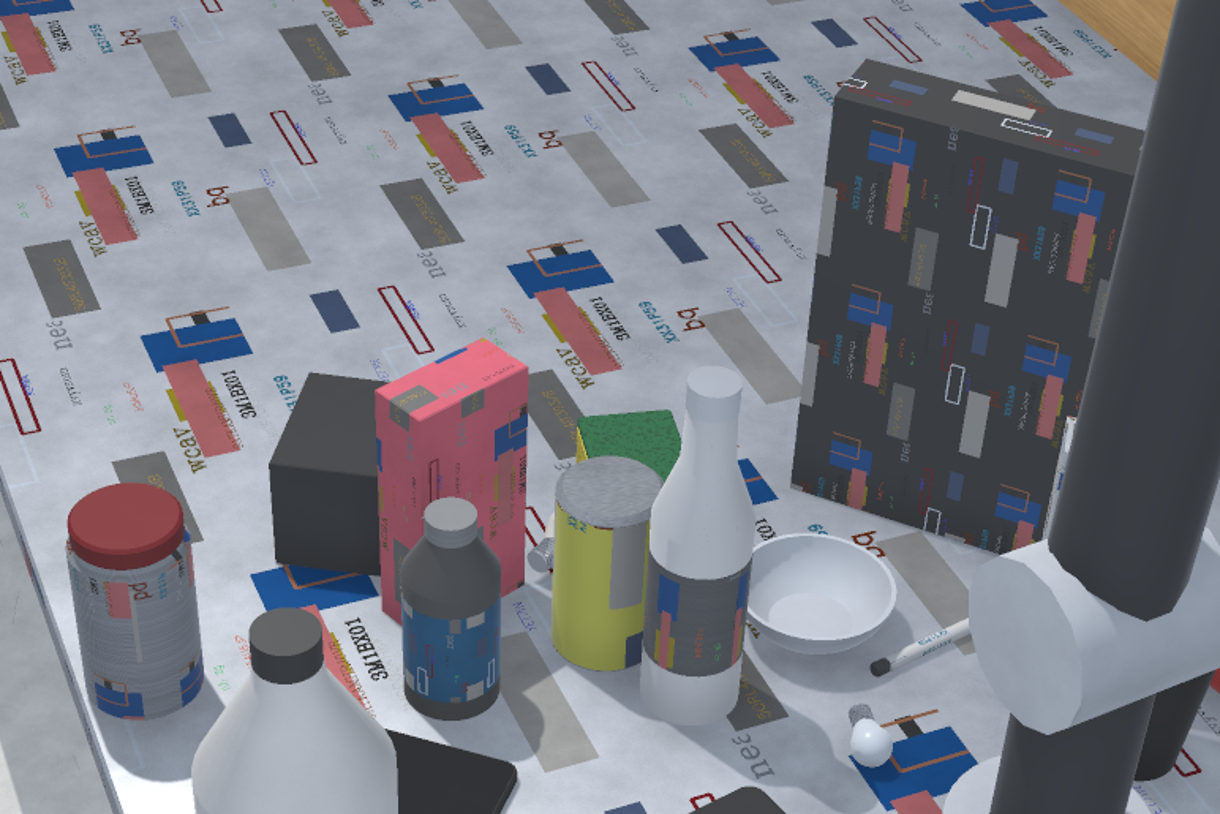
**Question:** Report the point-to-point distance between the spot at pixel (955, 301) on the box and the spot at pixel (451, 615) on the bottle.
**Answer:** 0.37 meters or so.

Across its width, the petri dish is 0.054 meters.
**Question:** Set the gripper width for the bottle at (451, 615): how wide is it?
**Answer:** 0.06 meters wide.

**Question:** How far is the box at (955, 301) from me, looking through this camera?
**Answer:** 1.39 meters, roughly.

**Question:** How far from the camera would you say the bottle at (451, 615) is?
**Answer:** Depth: 1.29 meters.

